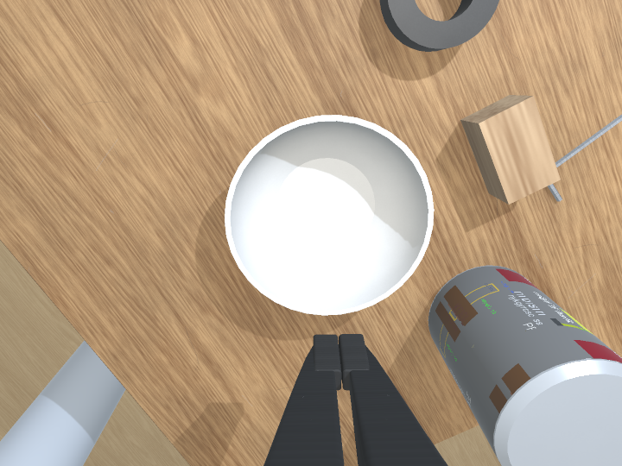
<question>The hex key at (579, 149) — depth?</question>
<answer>0.257 meters.</answer>
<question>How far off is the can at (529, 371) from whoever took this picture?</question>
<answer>0.188 meters.</answer>
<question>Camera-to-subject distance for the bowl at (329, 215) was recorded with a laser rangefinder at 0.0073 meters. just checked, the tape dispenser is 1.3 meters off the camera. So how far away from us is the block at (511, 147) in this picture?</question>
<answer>0.232 meters.</answer>
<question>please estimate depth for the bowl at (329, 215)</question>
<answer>It looks closer to 0.264 meters, so I'd double-check that 0.0073 meters.</answer>
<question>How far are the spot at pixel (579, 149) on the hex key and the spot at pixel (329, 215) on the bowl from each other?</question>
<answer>0.154 meters.</answer>
